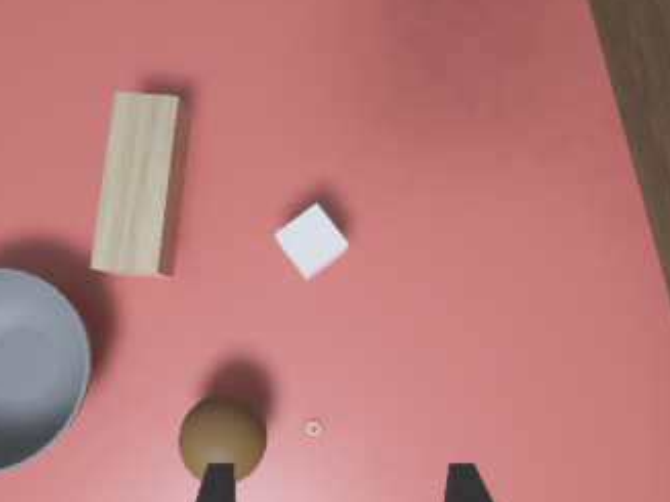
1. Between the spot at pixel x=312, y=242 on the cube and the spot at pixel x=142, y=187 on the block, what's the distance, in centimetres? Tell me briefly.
About 14.2 cm apart.
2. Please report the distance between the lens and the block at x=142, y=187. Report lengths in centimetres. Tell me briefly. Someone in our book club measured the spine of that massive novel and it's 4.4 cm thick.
Somewhere near 39.5 cm.
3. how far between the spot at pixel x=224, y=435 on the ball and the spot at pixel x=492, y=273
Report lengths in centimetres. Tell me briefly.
~25.8 cm
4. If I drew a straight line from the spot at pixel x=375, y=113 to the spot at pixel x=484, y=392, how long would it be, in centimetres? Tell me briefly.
roughly 26.1 cm
